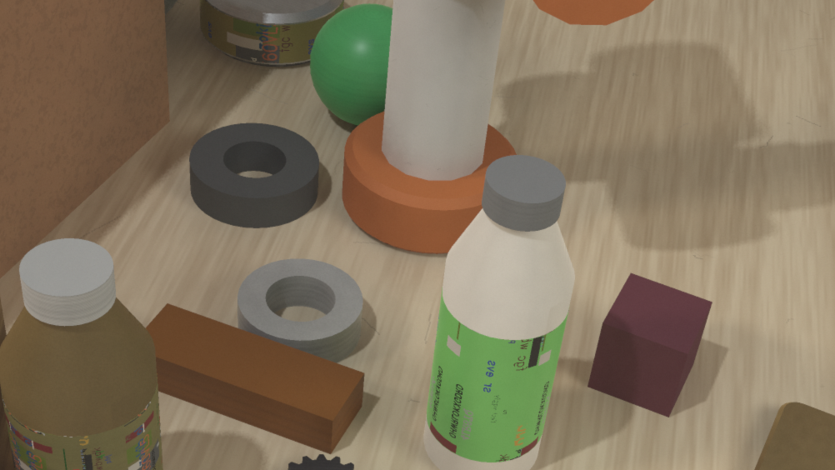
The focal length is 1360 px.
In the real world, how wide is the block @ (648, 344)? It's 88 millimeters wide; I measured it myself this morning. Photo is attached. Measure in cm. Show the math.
Real size ≈ 8.8 cm (given)
So the width is 8.8 cm.
